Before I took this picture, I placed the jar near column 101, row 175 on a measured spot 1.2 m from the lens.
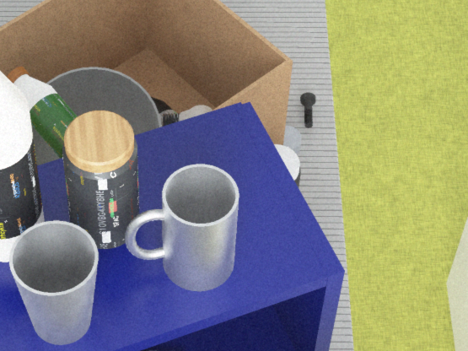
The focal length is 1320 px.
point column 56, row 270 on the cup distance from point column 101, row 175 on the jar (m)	0.11
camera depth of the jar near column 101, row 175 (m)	1.2
